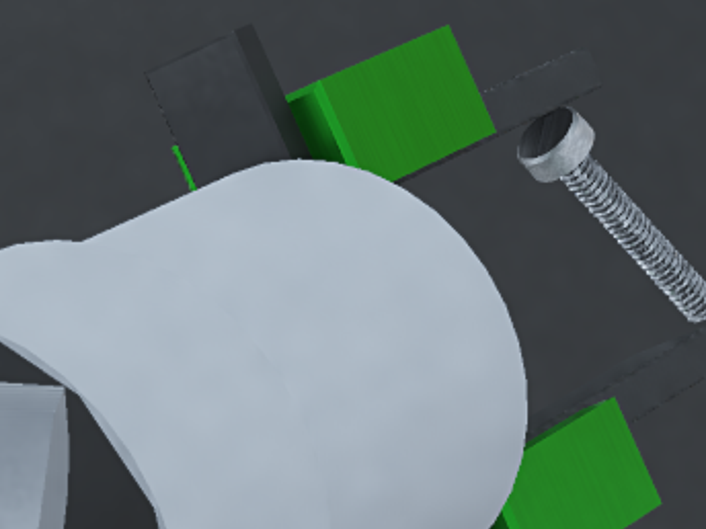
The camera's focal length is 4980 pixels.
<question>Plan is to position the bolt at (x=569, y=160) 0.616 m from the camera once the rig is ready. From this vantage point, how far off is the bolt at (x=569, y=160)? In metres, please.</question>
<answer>0.747</answer>
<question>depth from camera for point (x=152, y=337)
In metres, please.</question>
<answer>0.597</answer>
